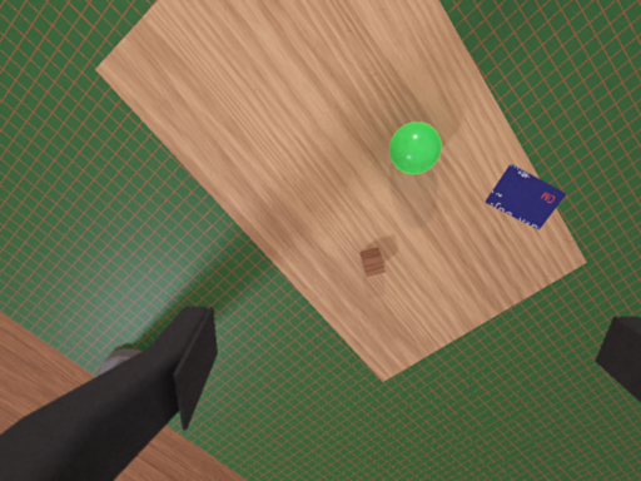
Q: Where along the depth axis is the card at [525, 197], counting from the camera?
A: About 42 cm.
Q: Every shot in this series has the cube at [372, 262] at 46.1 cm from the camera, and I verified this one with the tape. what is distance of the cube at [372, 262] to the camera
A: 46.1 cm.
